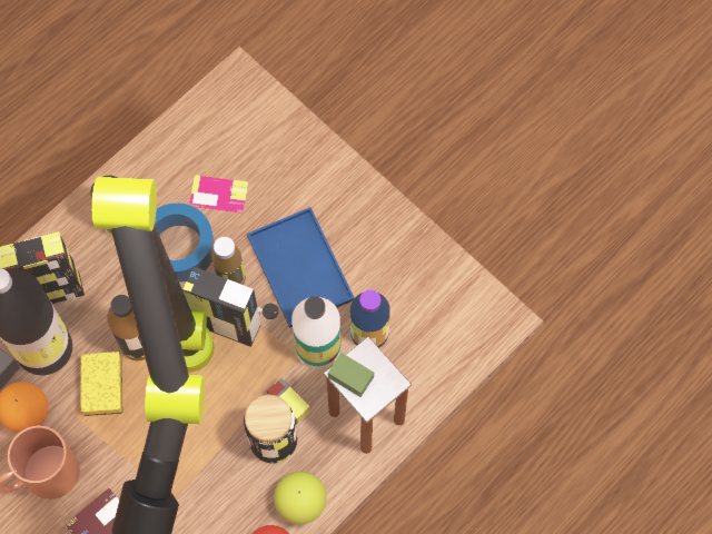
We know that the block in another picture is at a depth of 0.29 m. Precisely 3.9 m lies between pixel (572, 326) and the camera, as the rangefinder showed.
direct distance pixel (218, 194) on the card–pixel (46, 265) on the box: 0.4 m
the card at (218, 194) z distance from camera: 2.9 m
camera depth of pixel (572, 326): 3.9 m
